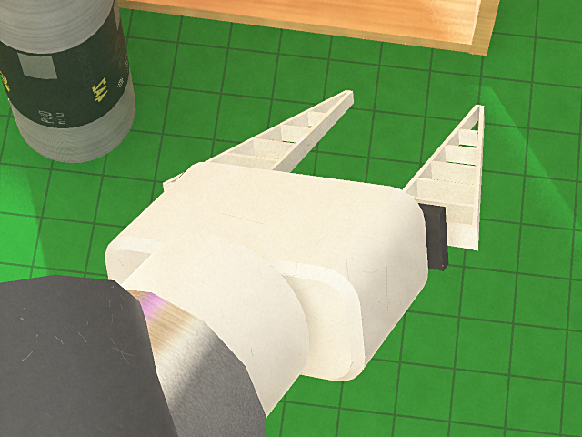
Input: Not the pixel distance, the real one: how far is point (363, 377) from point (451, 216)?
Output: ~22.2 centimeters
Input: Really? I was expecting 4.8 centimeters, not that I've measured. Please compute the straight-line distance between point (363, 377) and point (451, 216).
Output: They're about 22.2 centimeters apart.
